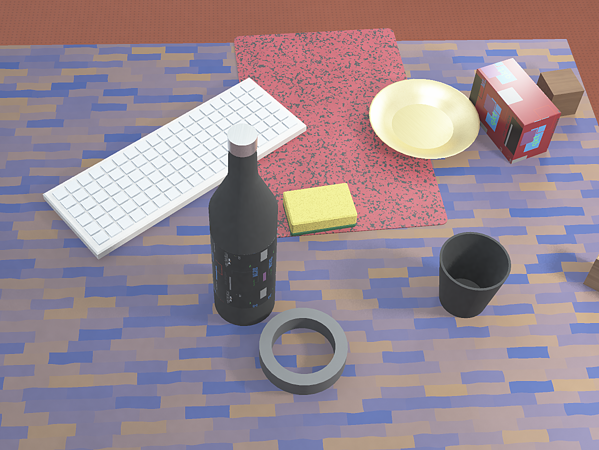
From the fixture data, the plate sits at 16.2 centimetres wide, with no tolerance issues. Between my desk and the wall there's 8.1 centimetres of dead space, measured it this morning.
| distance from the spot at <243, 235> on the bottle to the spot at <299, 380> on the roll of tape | 19.7 centimetres. |
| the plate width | 16.2 centimetres. |
